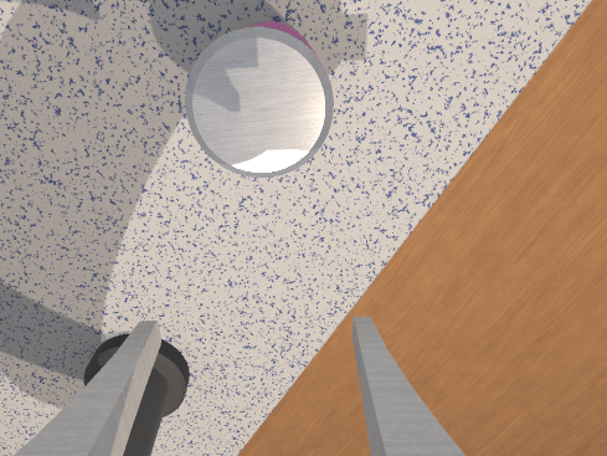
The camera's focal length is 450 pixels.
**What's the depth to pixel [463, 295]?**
140.9cm.

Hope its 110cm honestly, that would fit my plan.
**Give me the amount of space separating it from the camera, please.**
140.9cm.

